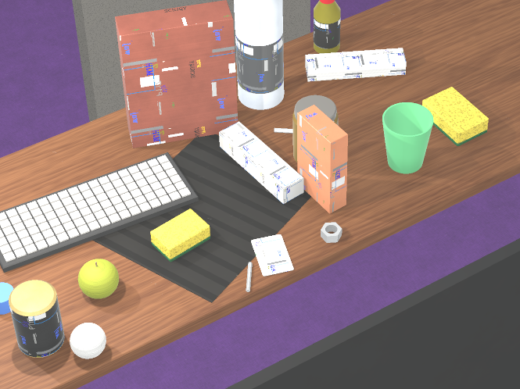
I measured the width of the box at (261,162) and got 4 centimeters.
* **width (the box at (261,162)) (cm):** 4
